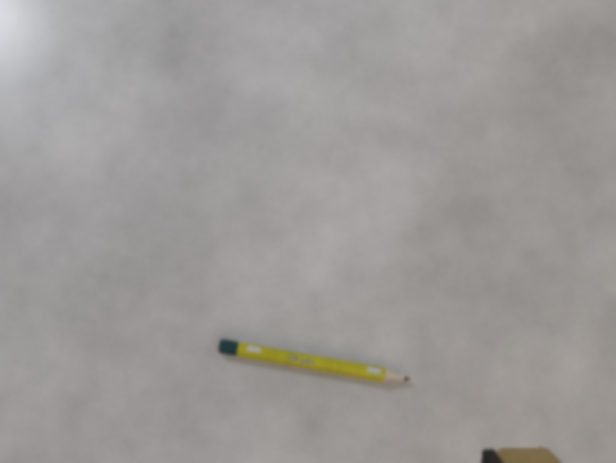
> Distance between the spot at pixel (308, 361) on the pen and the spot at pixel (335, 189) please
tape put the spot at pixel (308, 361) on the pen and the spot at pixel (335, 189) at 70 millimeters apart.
70 millimeters
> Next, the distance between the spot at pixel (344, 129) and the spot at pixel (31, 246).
About 136 millimeters
